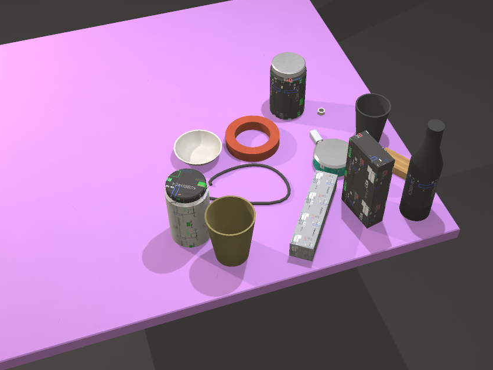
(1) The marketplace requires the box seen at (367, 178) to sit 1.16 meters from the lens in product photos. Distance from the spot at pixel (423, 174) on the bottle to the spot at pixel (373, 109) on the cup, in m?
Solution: 0.27 meters
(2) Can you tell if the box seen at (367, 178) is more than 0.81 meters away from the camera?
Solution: yep
